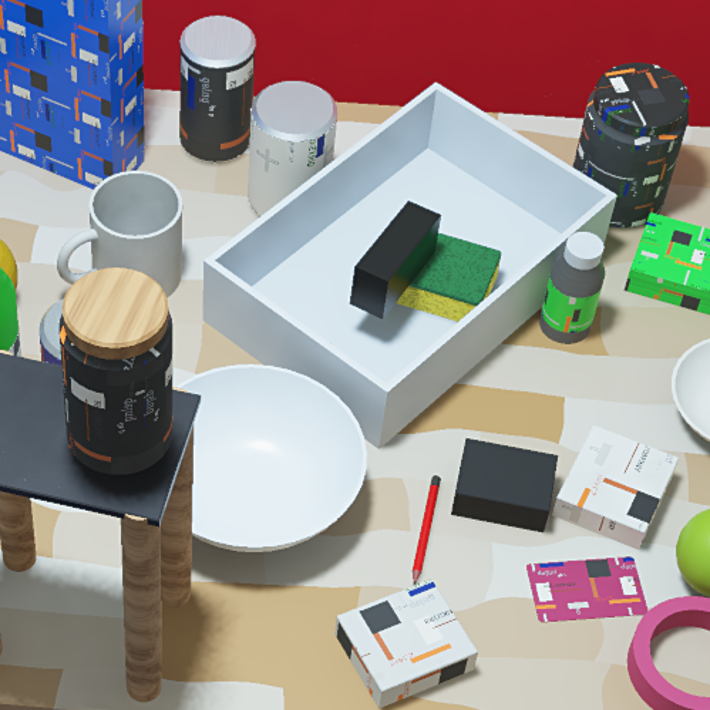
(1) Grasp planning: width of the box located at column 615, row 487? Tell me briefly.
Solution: Close to 0.072 m.
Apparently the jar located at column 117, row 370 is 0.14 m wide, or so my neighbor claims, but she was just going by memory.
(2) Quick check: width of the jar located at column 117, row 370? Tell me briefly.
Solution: Around 0.067 m, I'd say.
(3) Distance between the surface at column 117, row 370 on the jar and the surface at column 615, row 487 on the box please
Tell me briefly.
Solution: Around 0.526 m, point to point.
